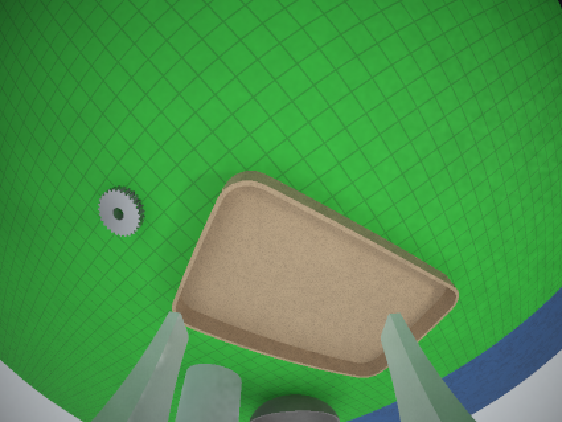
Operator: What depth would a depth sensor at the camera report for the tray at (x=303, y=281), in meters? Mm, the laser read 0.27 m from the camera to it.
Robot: 0.27 m
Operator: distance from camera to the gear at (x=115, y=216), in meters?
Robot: 0.23 m
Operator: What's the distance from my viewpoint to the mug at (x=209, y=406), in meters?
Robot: 0.275 m
